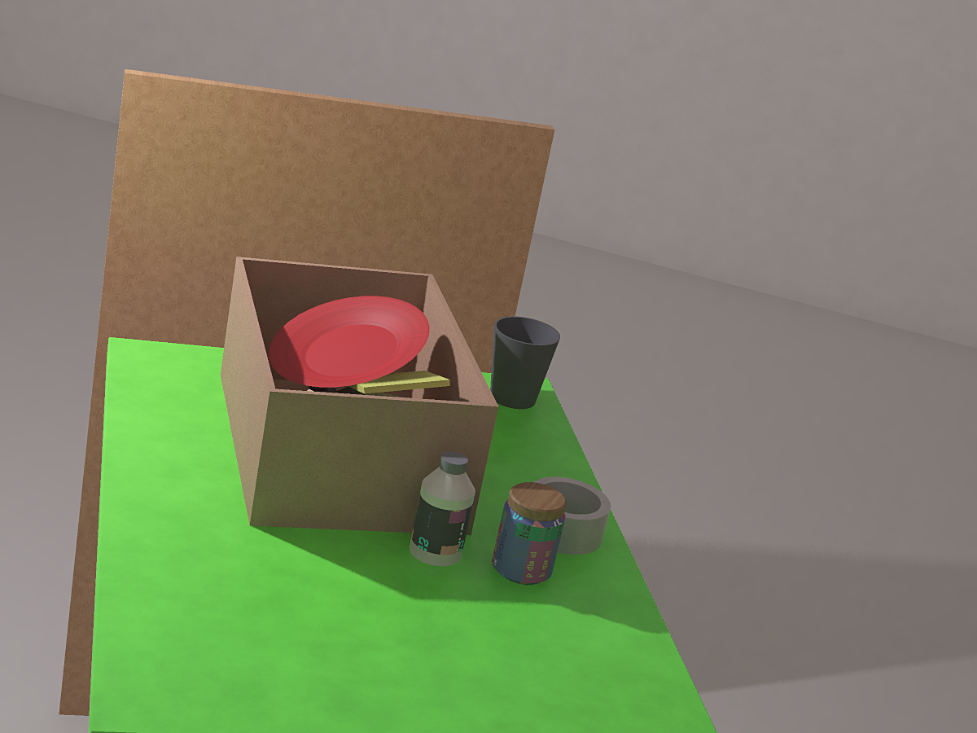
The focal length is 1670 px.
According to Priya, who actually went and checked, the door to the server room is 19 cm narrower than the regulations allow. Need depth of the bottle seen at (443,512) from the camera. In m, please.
1.85 metres
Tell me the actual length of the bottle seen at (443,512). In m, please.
0.13 metres
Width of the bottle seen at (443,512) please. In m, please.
0.06 metres
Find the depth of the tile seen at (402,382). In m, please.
1.97 metres
